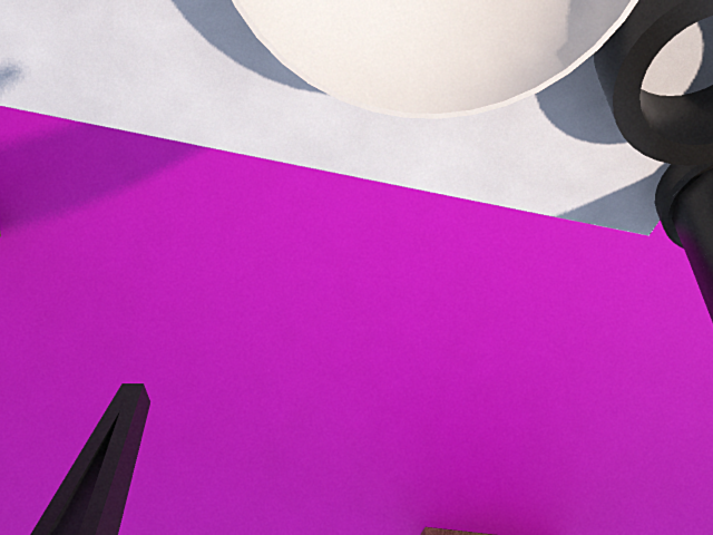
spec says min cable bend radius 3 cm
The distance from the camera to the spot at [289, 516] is 266 cm.
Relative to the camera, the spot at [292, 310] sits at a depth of 184 cm.
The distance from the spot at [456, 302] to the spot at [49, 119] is 99 cm.
